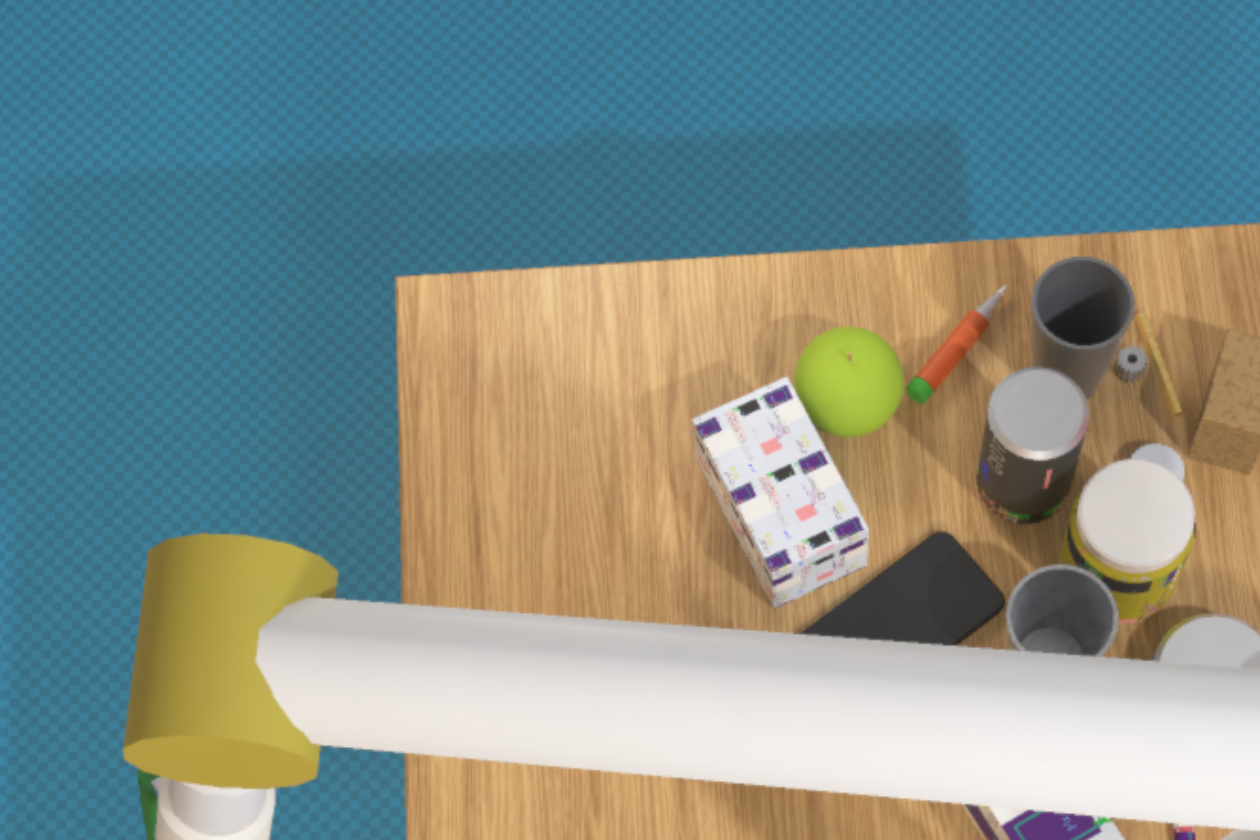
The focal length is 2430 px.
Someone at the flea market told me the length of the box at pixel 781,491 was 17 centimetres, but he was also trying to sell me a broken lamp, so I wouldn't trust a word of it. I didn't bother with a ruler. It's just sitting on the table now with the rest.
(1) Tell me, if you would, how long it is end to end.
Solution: about 14 centimetres
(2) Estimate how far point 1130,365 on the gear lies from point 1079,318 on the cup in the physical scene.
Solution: about 5 centimetres
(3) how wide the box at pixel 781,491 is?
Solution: about 8 centimetres
